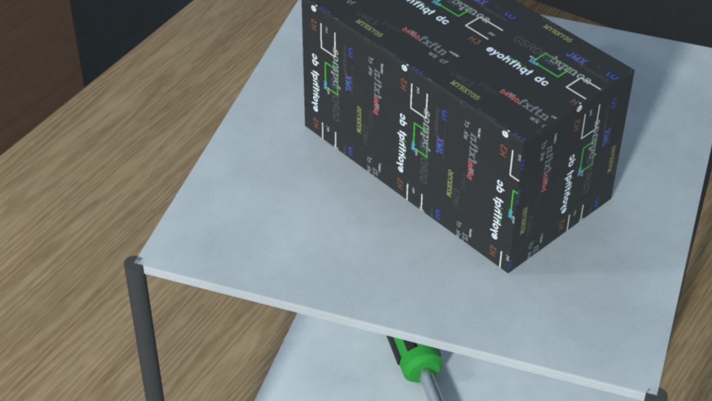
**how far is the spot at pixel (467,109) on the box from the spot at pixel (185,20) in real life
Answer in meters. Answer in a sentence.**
It's about 0.582 m.

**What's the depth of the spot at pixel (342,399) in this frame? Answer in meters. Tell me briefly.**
Around 0.799 m.

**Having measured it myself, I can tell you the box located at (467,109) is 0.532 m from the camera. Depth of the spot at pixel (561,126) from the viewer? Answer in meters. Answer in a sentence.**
That's 0.53 m.

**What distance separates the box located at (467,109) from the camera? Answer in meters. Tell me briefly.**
0.532 m.

